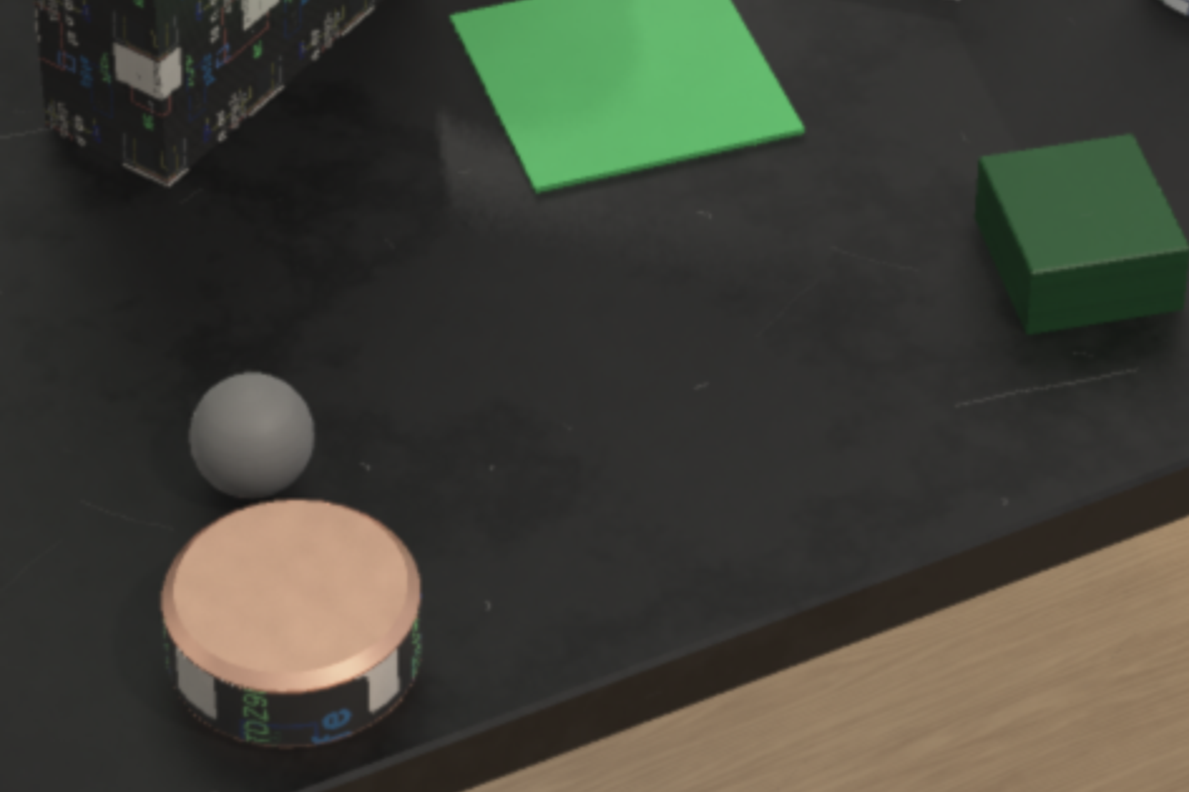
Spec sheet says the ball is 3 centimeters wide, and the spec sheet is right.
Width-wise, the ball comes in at 3 centimeters.
